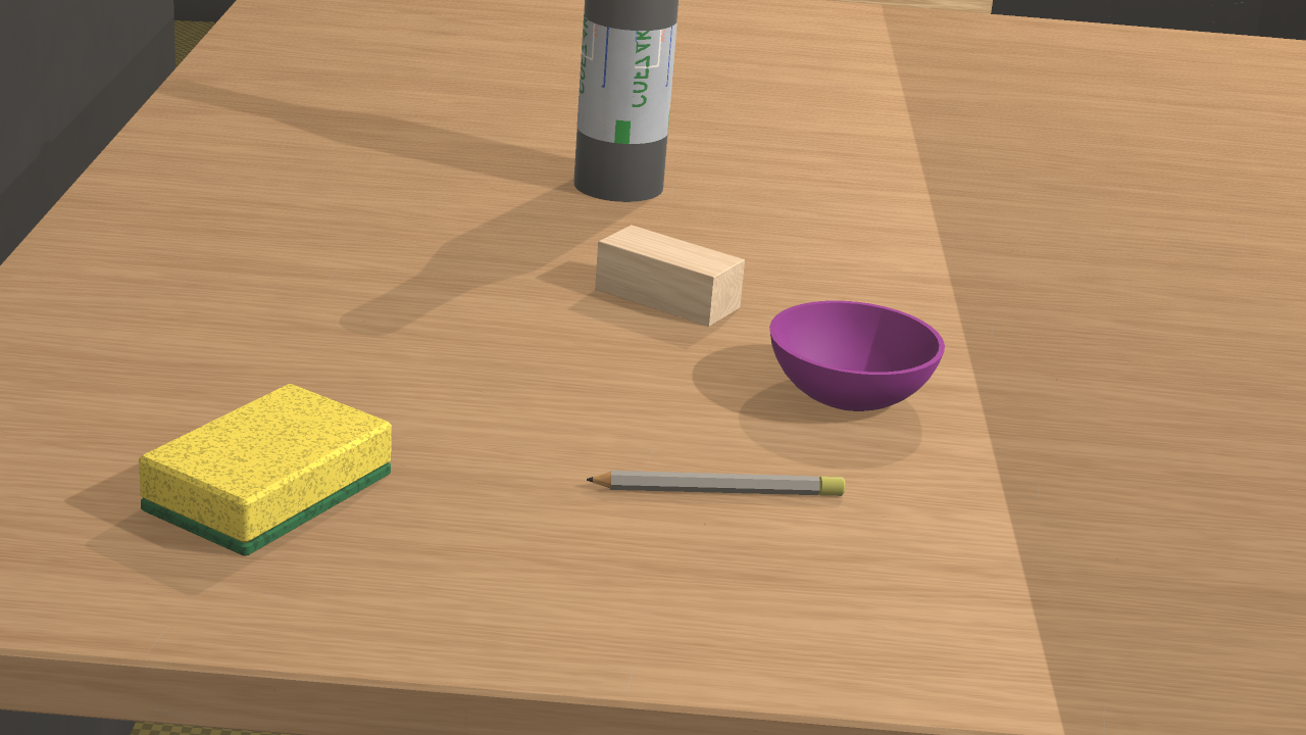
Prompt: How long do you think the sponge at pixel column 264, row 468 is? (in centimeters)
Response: approximately 10.9 cm

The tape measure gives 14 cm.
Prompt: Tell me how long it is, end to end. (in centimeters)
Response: 14 cm

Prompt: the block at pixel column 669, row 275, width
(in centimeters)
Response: approximately 5.5 cm

